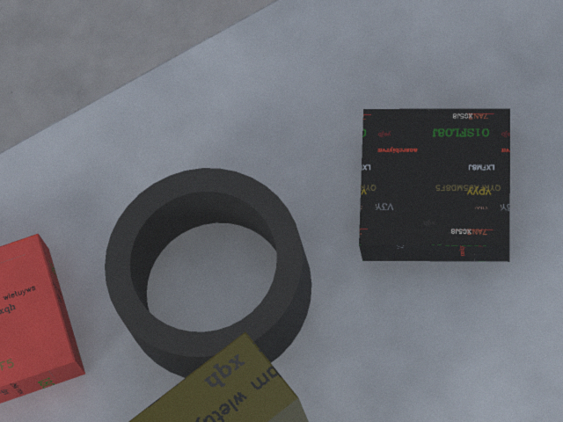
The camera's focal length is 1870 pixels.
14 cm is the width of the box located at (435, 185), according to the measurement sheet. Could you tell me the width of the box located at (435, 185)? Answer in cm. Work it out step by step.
Actual span = 14.0 cm (as stated)
So the width is 14.0 cm.
